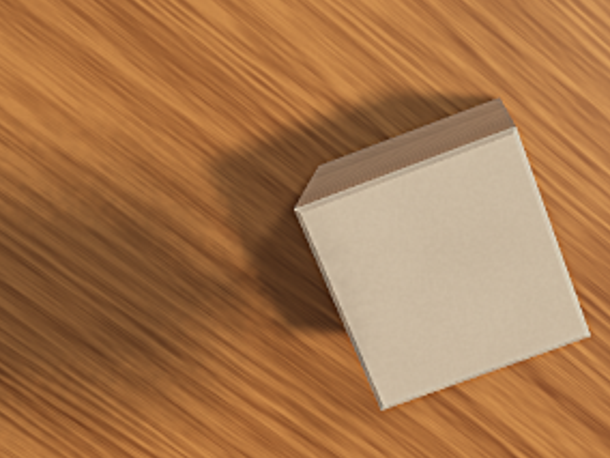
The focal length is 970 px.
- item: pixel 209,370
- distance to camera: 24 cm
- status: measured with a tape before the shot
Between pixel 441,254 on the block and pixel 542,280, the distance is 2 cm.
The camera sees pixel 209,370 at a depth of 24 cm.
